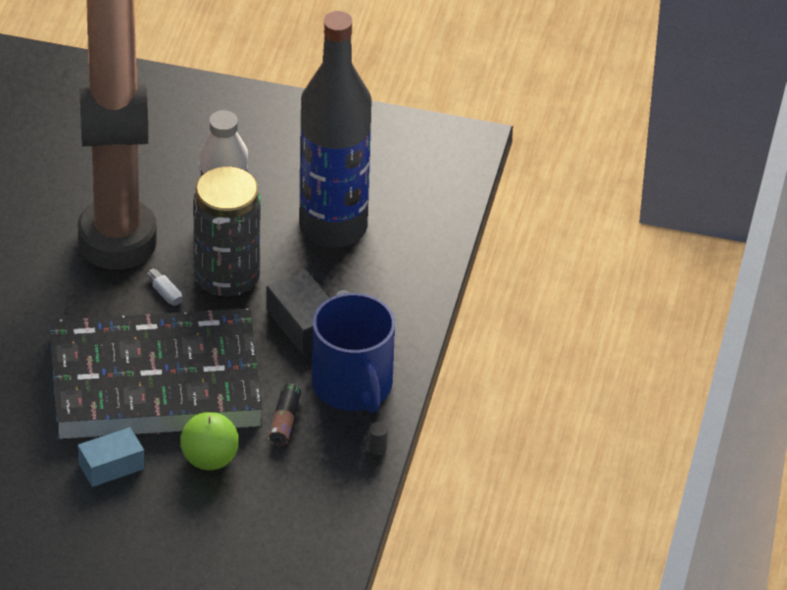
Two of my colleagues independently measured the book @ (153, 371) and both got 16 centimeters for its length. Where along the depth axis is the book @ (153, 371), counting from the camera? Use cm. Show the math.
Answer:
True size ≈ 16.0 cm (given)
Edge pixels: (53, 380), (257, 367)
Size in the image = √((257 − 53)² + (380 − 367)²) = 204 px
Focal length ≈ 4190 px
Distance = focal length × true size ÷ size in the image = 4190 × 16.0 ÷ 204 = 328.6 cm
